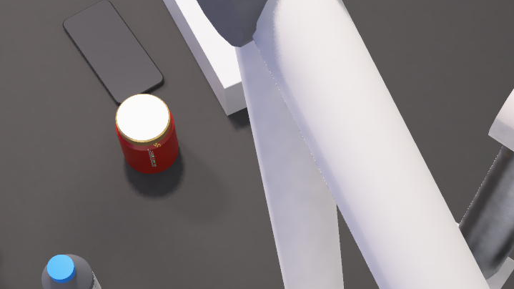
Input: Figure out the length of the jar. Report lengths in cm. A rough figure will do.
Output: 11
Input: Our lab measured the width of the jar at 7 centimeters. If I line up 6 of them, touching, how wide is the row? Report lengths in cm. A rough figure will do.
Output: 42
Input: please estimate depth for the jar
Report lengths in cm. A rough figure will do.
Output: 126
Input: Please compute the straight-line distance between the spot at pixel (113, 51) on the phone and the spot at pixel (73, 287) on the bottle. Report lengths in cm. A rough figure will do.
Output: 38
